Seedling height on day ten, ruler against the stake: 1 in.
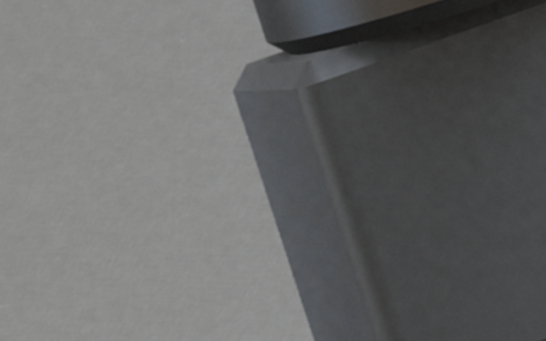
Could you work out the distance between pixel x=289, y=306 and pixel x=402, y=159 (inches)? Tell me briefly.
Estimated: 94.5 in.

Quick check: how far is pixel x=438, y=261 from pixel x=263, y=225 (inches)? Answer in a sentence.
I'd say 100.2 in.

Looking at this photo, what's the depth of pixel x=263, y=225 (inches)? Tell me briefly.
About 121.7 in from the camera.

